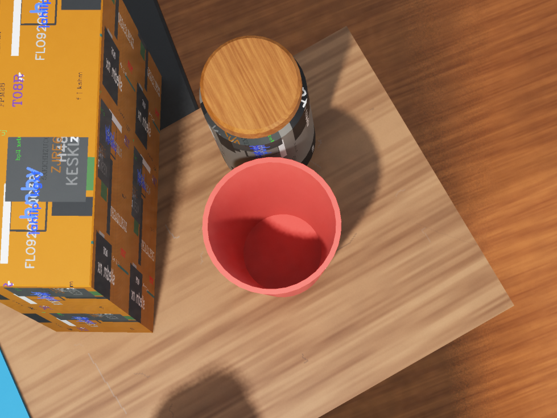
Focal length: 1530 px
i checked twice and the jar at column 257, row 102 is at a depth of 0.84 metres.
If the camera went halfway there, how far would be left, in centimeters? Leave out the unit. 42
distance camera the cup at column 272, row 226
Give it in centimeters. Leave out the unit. 96.3
